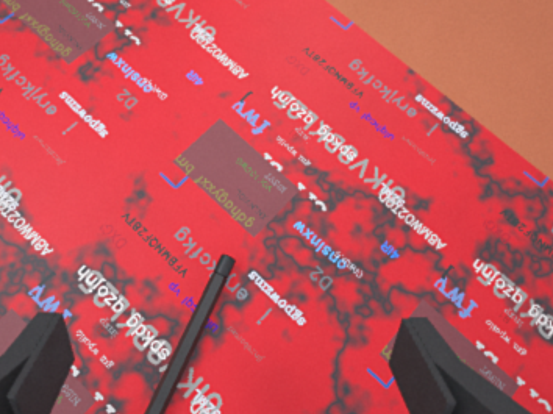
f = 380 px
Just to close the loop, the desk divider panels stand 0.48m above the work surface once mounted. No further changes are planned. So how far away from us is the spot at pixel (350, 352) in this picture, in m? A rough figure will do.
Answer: 0.24m
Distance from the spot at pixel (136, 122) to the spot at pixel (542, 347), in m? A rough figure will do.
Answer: 0.3m
